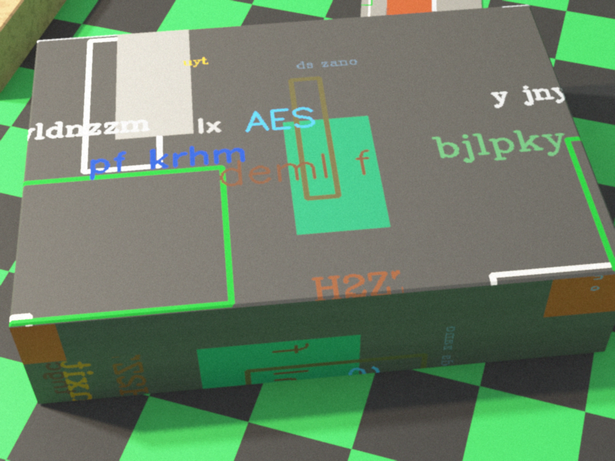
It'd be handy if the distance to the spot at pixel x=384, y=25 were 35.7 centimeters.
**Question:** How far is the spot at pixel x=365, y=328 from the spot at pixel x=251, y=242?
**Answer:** 4.5 centimeters

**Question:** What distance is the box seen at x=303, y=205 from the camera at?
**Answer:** 34.4 centimeters

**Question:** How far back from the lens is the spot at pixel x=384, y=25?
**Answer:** 40.3 centimeters

